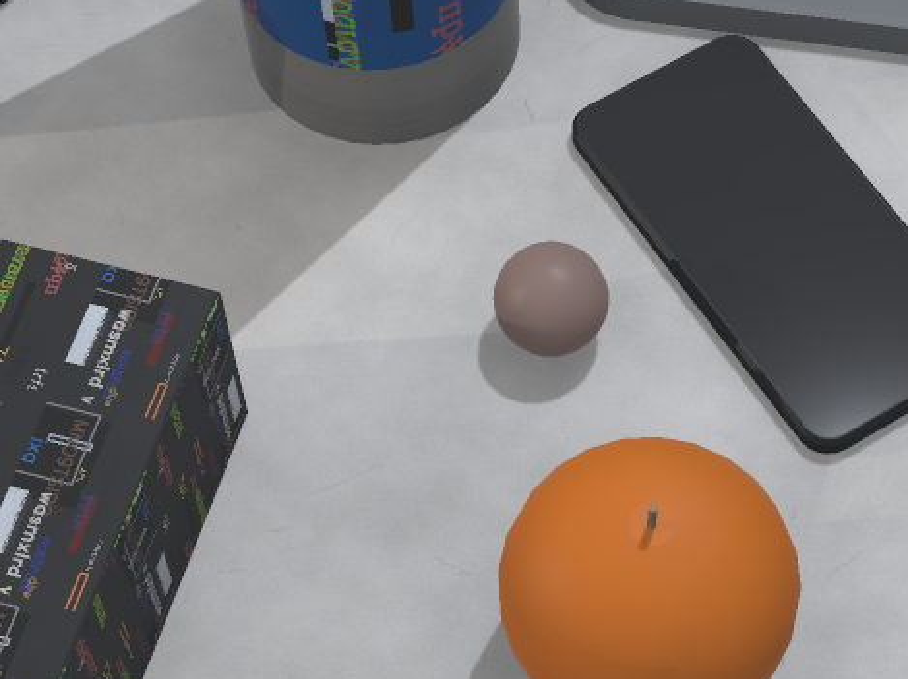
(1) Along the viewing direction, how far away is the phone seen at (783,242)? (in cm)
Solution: 81.7 cm.
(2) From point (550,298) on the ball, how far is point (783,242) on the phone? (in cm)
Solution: 8.2 cm.
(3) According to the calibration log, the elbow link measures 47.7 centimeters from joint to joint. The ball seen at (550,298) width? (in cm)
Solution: 3.3 cm.
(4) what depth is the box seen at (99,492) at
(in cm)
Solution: 70.2 cm.
